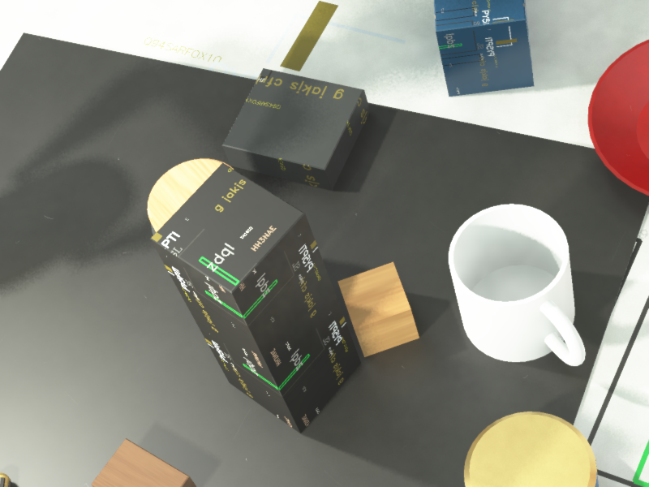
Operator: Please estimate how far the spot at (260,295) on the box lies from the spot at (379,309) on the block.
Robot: 150 millimeters
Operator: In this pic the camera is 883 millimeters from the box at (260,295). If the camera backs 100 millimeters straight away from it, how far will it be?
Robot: 983 millimeters
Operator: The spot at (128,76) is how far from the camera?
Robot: 1230 millimeters
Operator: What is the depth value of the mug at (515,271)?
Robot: 1050 millimeters
